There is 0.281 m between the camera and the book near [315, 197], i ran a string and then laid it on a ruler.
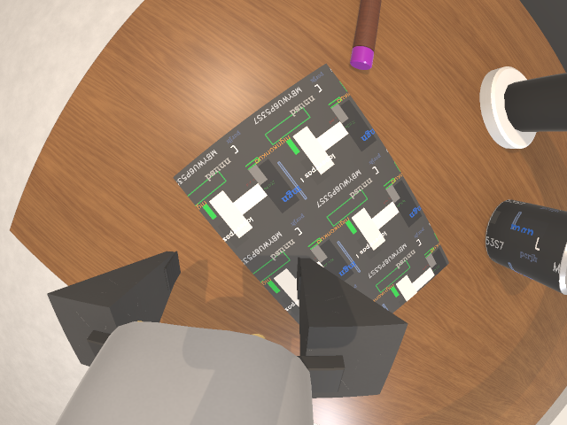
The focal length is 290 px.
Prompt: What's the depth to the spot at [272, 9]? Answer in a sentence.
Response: The depth is 0.259 m.

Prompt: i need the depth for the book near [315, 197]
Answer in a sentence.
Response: It's 0.281 m away.

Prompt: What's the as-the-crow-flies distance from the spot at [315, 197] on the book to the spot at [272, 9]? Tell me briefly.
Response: 0.207 m

